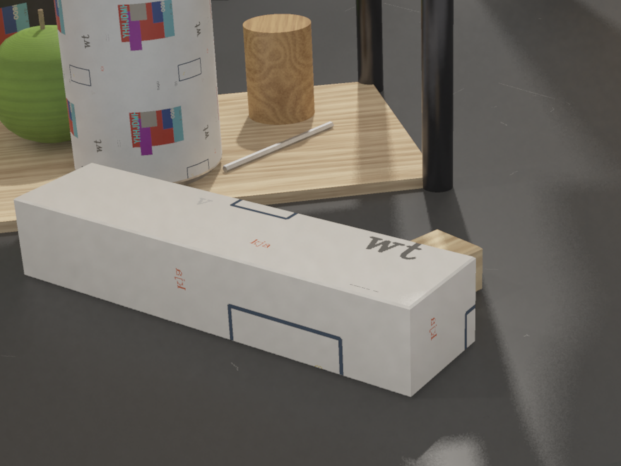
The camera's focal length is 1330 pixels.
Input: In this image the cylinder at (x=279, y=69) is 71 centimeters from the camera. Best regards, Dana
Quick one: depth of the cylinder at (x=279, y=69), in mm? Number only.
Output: 710
